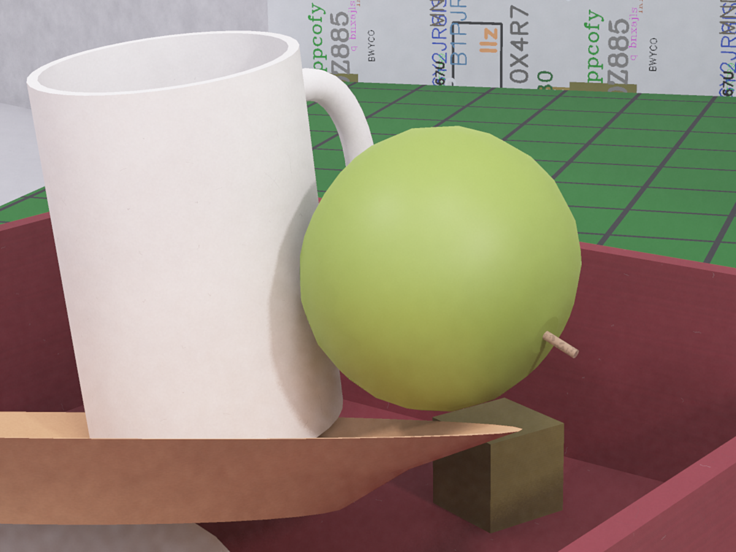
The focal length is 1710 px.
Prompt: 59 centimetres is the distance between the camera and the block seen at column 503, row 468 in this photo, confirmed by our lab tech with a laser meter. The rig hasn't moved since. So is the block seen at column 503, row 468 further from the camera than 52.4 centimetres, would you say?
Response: Yes.

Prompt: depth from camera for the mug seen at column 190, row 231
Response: The camera is 53.8 centimetres from the mug seen at column 190, row 231.

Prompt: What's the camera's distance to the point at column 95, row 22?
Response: 567.7 centimetres from the camera.

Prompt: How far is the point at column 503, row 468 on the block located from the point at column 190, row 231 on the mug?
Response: It comes to 14 centimetres.

